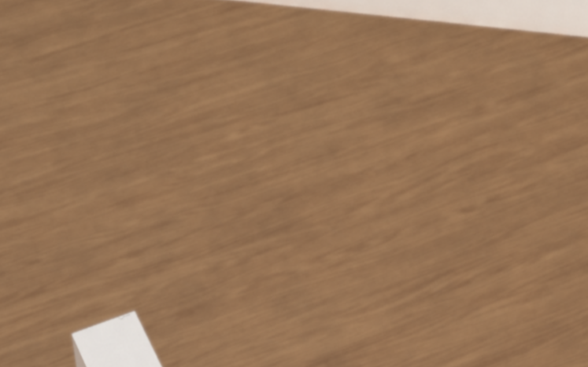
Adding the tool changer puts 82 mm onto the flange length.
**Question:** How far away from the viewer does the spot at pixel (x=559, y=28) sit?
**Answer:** Roughly 251 mm.

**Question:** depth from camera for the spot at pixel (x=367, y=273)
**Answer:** Somewhere near 1540 mm.

